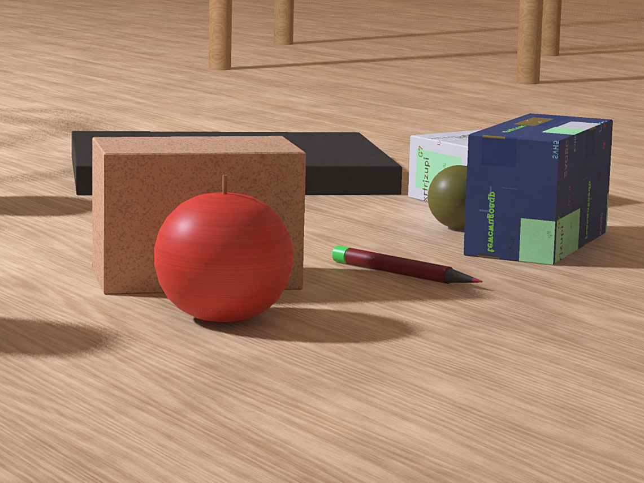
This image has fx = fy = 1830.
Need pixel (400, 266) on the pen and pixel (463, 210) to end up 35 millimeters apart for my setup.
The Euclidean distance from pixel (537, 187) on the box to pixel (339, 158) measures 300 millimeters.
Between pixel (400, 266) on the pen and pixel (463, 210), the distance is 148 millimeters.
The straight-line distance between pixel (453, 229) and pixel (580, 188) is 107 millimeters.
